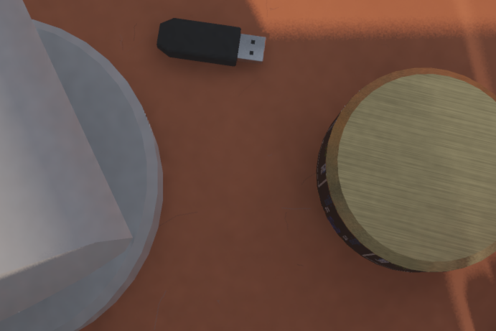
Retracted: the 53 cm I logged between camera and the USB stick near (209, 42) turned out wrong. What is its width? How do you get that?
Distance from the camera ≈ 30.1 cm
Opposite edges: (208, 62), (213, 23)
Apparent span = sqrt((213 - 208)^2 + (62 - 23)^2) = 39 px
Focal length ≈ 660 px
Physical span = distance from the camera * apparent span / focal length = 30.1 * 39 / 660 = 1.8 cm
